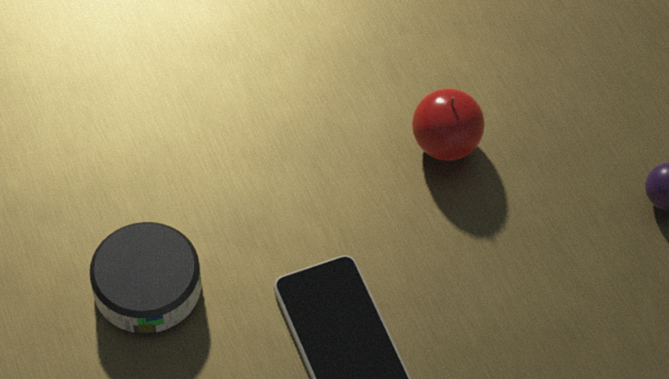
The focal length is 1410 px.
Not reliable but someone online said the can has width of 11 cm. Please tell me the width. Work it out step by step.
Depth: about 108.8 cm
Edge pixels: (91, 285), (200, 270)
Apparent span = sqrt((200 - 91)^2 + (285 - 270)^2) = 110 px
Actual span = depth * apparent span / focal length = 108.8 * 110 / 1410 = 8.5 cm
